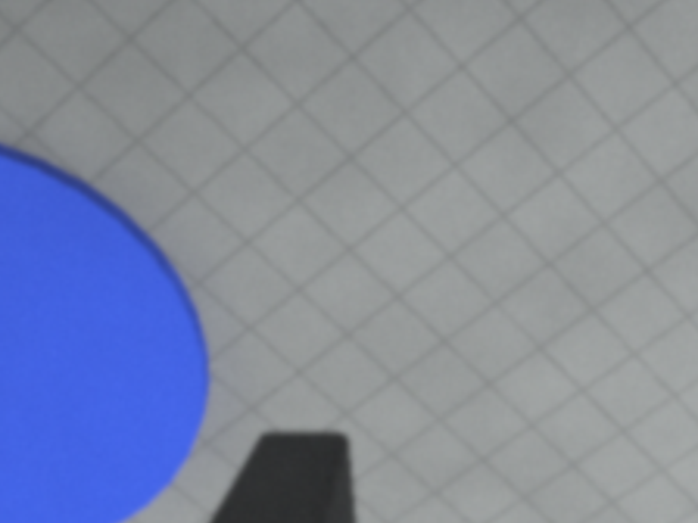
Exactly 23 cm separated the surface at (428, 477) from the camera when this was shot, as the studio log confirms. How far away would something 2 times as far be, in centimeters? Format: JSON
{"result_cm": 46}
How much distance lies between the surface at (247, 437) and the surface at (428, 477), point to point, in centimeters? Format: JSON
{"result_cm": 3.6}
